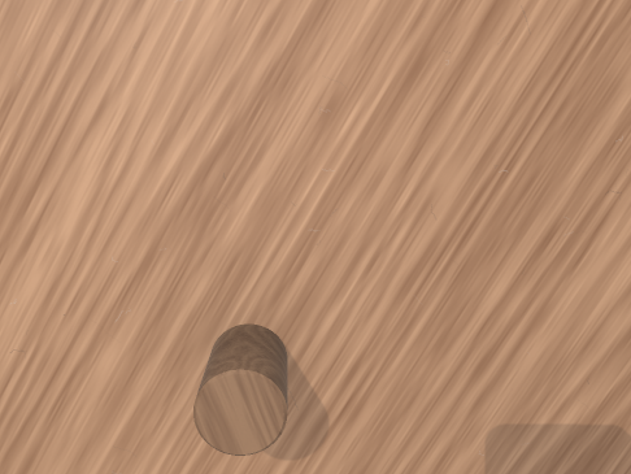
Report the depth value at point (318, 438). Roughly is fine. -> 23 cm or so.
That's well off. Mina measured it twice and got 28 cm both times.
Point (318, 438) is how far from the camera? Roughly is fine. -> According to the information above, 28 cm.
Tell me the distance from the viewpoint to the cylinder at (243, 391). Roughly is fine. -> The camera is 22 cm from the cylinder at (243, 391).
